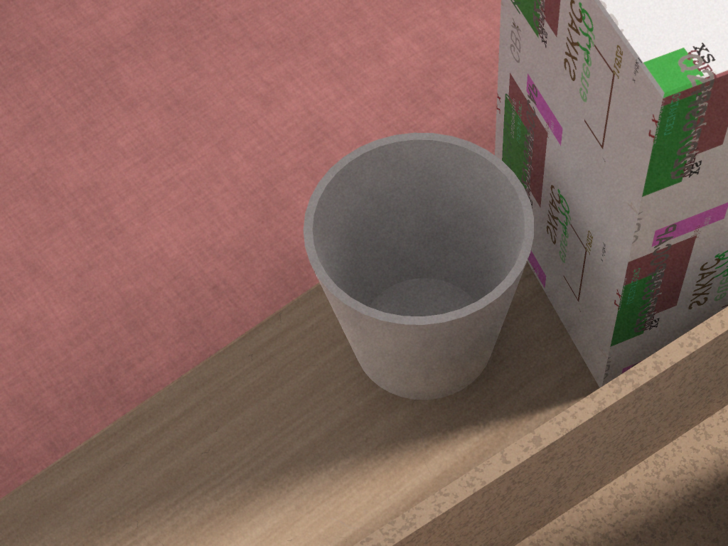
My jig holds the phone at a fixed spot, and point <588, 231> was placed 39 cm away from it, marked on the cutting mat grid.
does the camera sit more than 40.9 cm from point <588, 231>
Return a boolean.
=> false
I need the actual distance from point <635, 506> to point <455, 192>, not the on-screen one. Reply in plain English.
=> It comes to 11.6 cm.
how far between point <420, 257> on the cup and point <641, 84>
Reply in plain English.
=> I get 15.1 cm.
